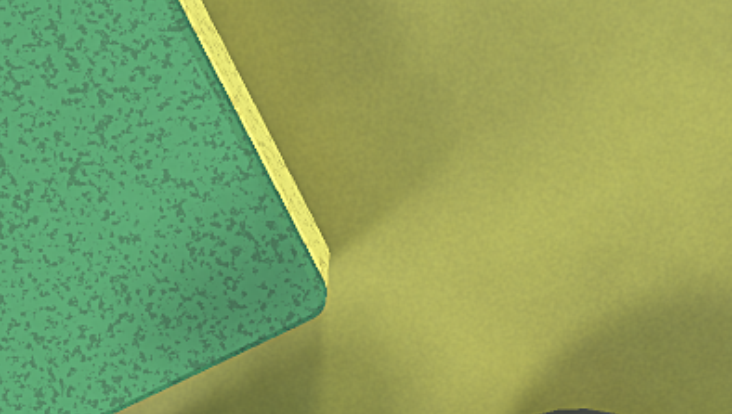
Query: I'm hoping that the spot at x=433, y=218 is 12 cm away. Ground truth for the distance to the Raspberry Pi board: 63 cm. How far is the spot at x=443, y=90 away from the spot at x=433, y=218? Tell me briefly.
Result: roughly 2.1 cm
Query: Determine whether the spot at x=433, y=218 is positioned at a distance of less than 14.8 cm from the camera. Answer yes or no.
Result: no
